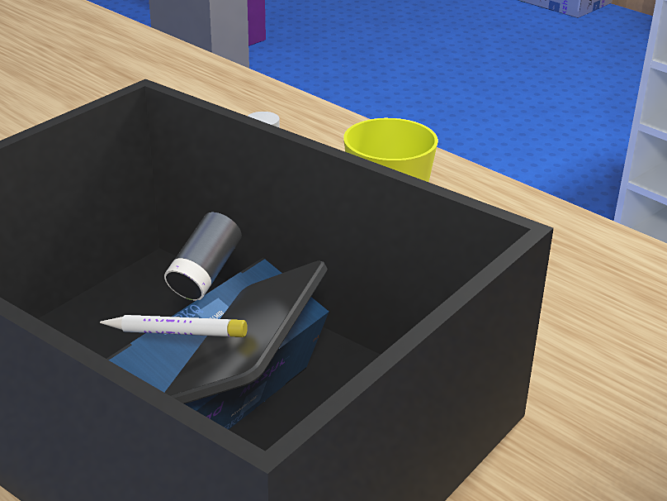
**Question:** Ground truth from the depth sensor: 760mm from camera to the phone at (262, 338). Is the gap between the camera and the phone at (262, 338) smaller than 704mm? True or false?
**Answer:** false

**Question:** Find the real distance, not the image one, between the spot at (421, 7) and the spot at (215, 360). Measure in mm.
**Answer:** 3345mm

